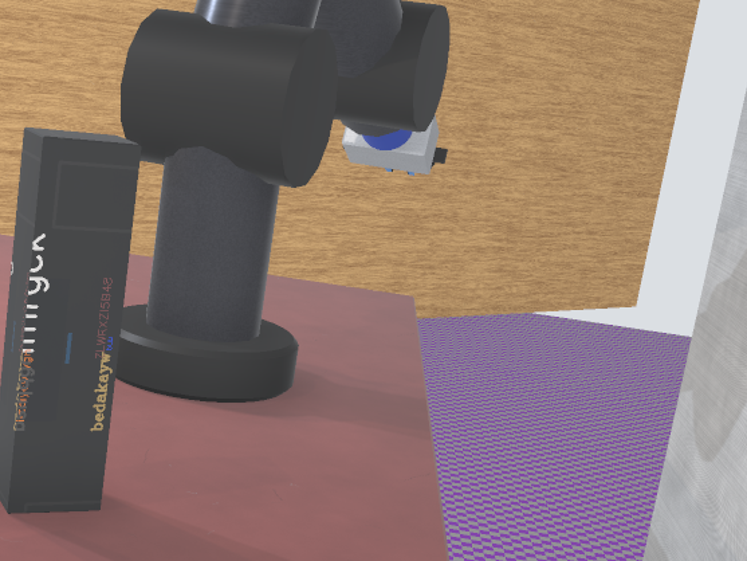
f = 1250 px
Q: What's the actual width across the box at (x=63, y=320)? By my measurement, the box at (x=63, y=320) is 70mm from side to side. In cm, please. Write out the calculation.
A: Physical size ≈ 7.0 cm (given)
So the width is 7.0 cm.
